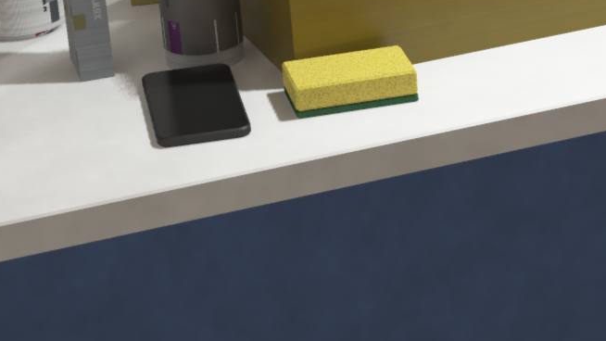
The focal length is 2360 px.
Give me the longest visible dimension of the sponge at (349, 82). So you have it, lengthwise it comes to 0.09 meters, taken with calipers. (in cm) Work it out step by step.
Real size ≈ 9.0 cm (your figure)
Answer: 9.0 cm
